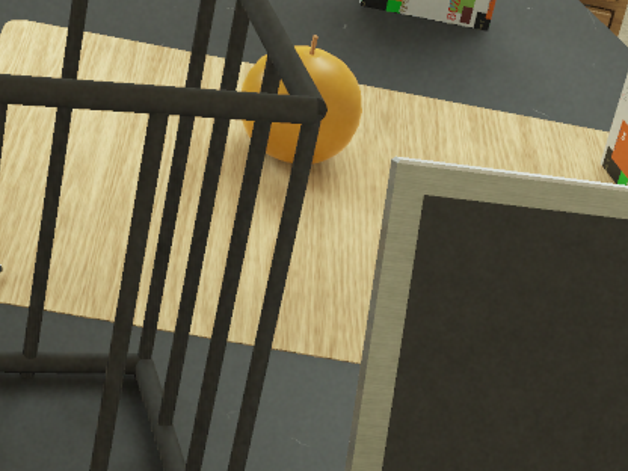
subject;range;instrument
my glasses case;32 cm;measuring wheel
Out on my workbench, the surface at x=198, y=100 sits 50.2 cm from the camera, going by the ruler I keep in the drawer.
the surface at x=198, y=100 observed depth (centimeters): 50.2
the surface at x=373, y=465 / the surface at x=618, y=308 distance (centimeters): 7.9
